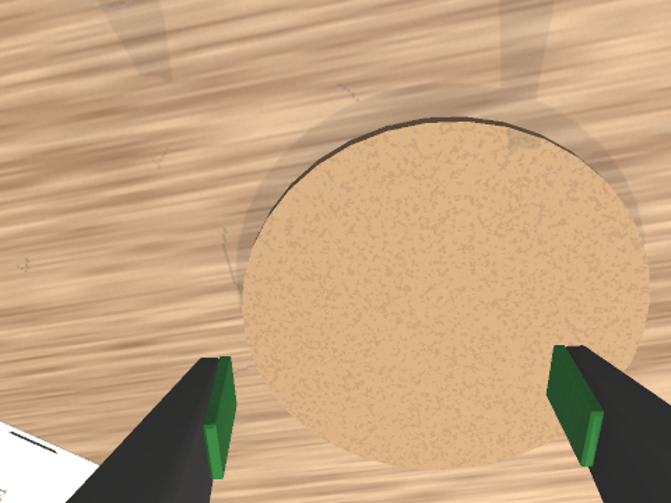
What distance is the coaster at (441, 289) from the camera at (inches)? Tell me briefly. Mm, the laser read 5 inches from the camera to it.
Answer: Using the given value, 5 inches.
